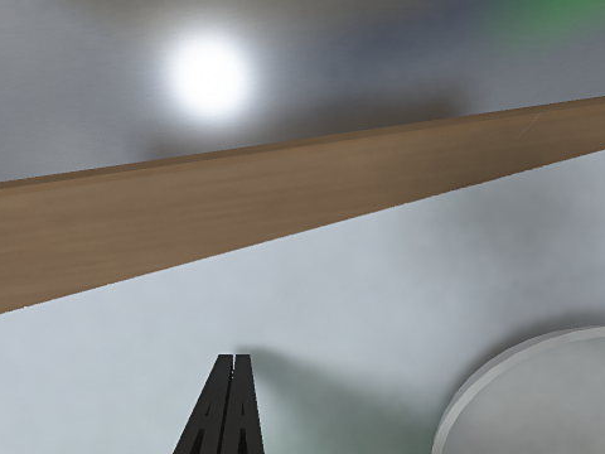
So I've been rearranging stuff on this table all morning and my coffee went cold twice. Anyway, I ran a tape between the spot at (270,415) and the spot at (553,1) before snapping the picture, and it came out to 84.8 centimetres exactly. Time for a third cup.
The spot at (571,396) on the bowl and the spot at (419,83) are 67.1 centimetres apart.
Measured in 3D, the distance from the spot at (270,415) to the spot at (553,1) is 84.8 centimetres.
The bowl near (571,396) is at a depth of 12.7 centimetres.
